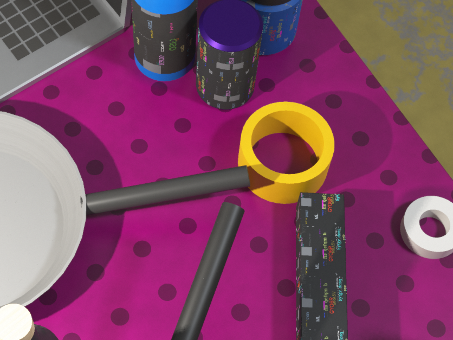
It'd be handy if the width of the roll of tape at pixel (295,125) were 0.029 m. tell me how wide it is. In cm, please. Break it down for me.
Distance ≈ 103.3 cm
Edges: (240, 141), (329, 163)
Apparent size = sqrt((329 - 240)^2 + (163 - 141)^2) = 92 px
Focal length ≈ 1000 px
Physical size = distance * apparent size / focal length = 103.3 * 92 / 1000 = 9.5 cm
